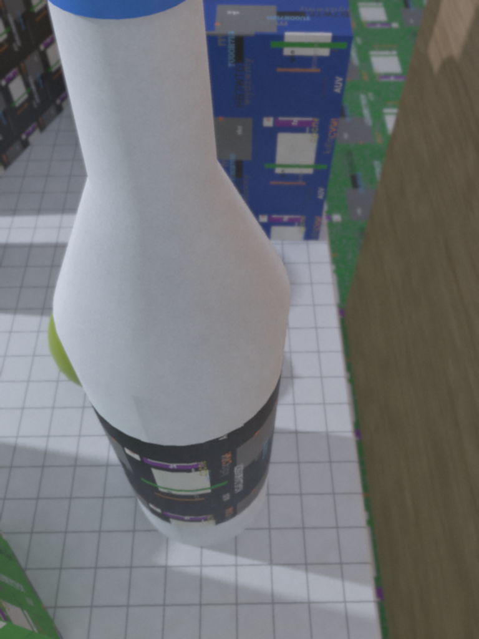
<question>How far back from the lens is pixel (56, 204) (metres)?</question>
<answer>0.465 metres.</answer>
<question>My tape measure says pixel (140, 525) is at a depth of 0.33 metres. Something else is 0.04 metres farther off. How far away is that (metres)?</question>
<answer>0.37 metres.</answer>
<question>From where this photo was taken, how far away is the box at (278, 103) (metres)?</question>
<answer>0.345 metres.</answer>
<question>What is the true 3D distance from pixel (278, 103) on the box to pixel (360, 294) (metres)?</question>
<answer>0.913 metres.</answer>
